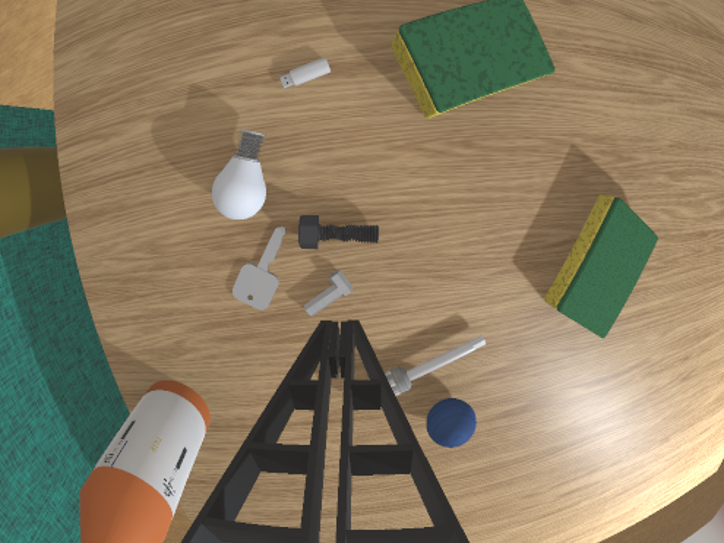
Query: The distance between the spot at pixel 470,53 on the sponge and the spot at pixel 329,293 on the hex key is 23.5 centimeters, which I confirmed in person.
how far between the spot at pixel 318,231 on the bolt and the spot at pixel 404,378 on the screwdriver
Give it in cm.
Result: 16.2 centimeters
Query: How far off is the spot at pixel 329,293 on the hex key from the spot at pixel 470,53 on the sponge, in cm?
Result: 23.5 centimeters
